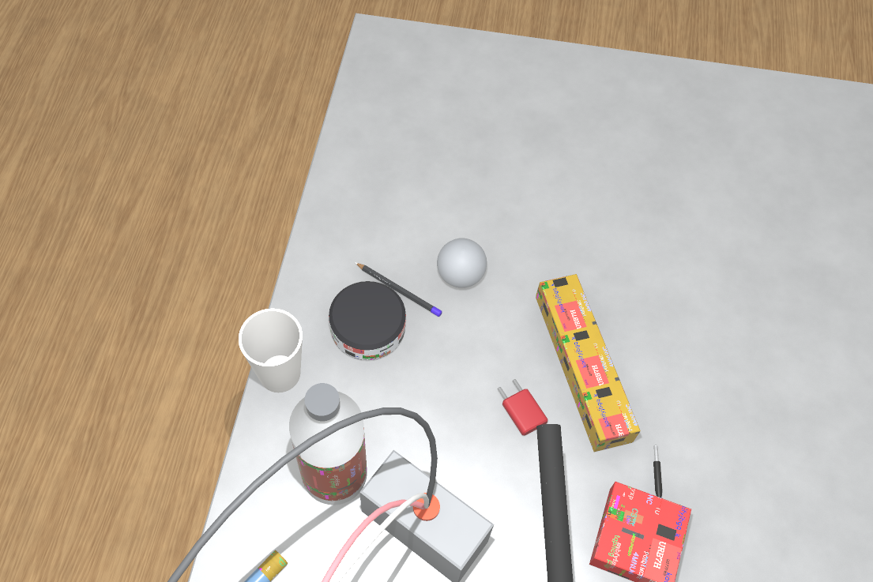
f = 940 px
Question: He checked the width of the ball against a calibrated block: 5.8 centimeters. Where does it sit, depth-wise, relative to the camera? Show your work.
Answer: True span = 5.8 cm (your figure)
Opposite edges: (437, 263), (487, 263)
Span in the image = 487 - 437 = 50 px
Distance = focal length * true span / span in the image = 940 * 5.8 / 50 = 109.0 cm
